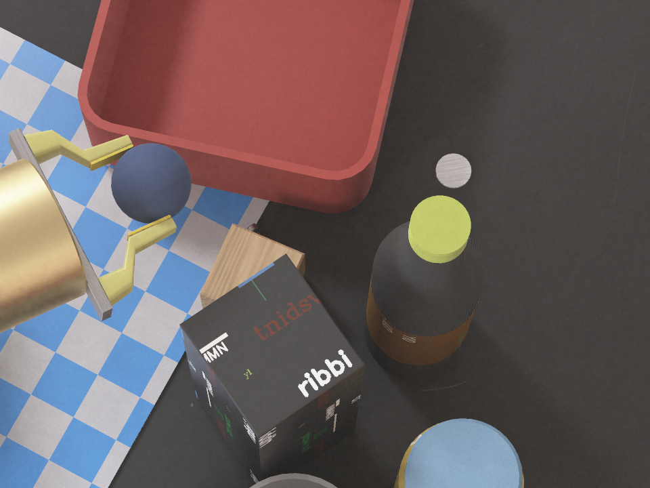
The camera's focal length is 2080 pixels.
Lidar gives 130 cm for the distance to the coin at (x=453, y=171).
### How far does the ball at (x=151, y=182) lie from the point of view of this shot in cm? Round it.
104 cm

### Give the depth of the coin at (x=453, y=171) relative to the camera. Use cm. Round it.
130 cm

